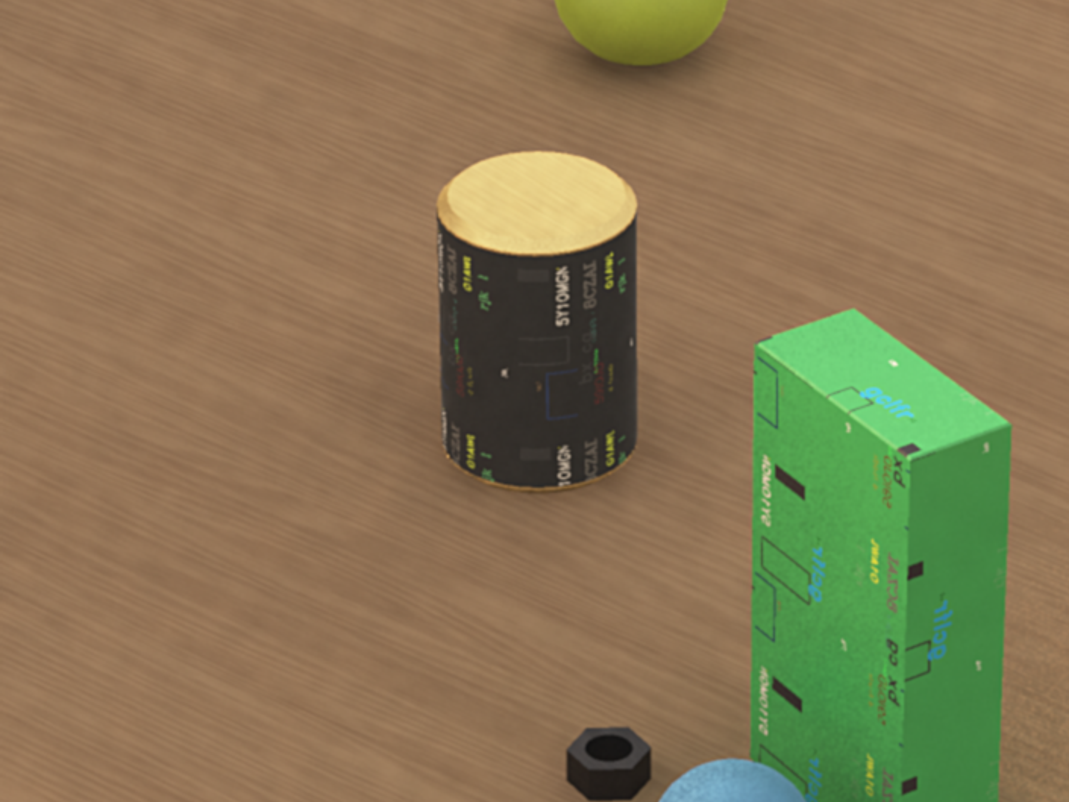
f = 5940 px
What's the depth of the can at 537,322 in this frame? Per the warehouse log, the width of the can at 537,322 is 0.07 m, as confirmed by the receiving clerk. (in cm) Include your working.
True size = 7.0 cm (as stated)
Edge pixels: (440, 322), (636, 322)
Size in the image = 636 - 440 = 196 px
Depth = focal length · true size / size in the image = 5940 · 7.0 / 196 = 212.1 cm
